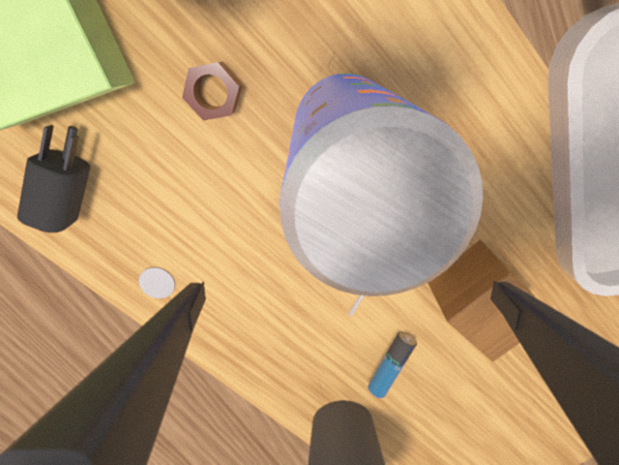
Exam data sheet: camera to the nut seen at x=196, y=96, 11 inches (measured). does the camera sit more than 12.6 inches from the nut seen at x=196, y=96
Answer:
No
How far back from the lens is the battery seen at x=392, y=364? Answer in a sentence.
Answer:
Seen from the camera, the battery seen at x=392, y=364 lies at a depth of 14.5 inches.
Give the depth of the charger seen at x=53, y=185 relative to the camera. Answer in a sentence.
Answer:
The distance between the lens and the charger seen at x=53, y=185 is 10.9 inches.
